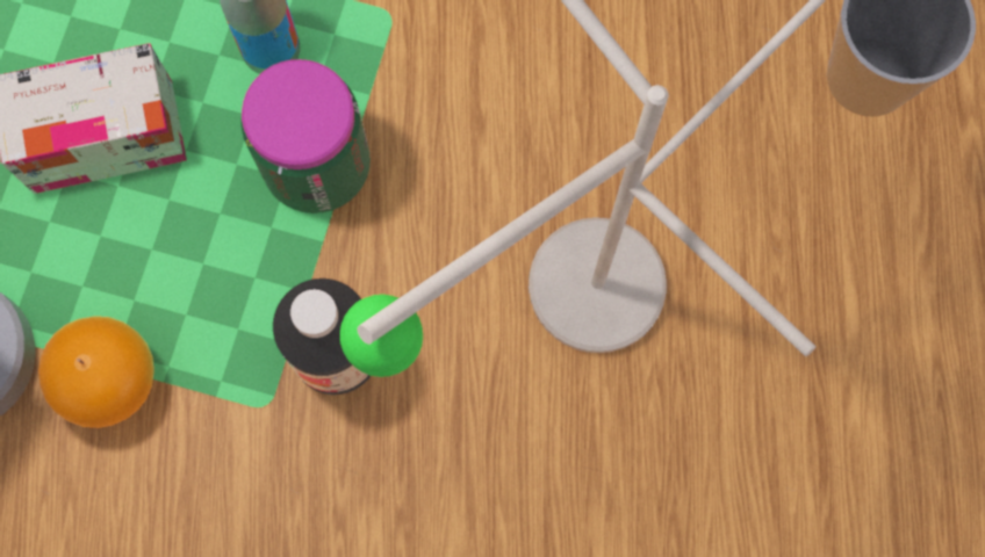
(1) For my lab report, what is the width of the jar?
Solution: 0.082 m
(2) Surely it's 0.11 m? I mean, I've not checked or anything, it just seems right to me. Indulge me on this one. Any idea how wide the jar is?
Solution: 0.082 m
